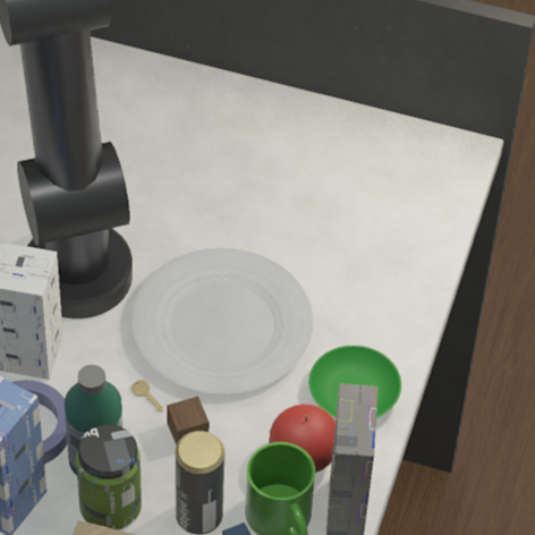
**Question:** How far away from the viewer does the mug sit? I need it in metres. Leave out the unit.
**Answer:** 2.5

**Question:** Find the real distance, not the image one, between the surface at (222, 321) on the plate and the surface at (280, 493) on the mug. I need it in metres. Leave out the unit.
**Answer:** 0.25

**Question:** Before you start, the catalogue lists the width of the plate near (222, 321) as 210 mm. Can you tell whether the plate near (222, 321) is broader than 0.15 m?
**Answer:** yes

